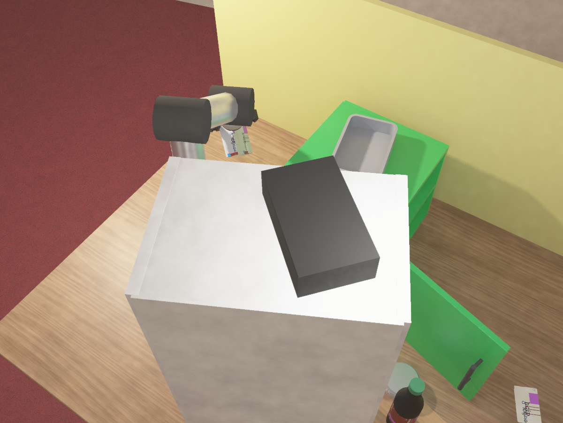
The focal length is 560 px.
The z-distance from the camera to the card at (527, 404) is 131cm.
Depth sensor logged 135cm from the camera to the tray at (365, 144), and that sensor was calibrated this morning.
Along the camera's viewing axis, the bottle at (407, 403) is 109cm out.
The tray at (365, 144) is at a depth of 135cm.
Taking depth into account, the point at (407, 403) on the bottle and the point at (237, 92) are 68cm apart.
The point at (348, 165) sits 131cm from the camera.
